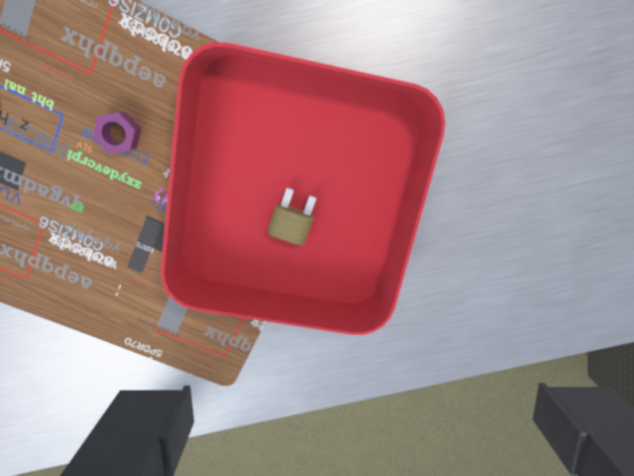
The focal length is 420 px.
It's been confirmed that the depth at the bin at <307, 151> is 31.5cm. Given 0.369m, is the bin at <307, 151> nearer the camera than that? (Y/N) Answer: Y
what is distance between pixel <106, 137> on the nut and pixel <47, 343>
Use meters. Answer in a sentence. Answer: I get 0.192m.
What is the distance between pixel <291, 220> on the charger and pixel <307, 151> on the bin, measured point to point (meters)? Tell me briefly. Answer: Straight line: 0.054m.
